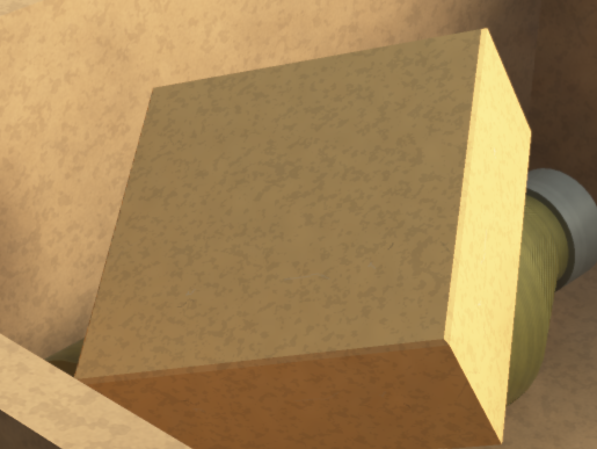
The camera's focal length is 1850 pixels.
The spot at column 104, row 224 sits 0.422m from the camera.
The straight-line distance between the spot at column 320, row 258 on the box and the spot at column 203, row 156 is 0.041m.
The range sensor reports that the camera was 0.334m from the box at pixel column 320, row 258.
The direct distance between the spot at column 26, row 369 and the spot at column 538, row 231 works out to 0.214m.
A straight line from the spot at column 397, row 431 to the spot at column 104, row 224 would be 0.127m long.
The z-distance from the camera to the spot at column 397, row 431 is 0.333m.
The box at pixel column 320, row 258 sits 0.334m from the camera.
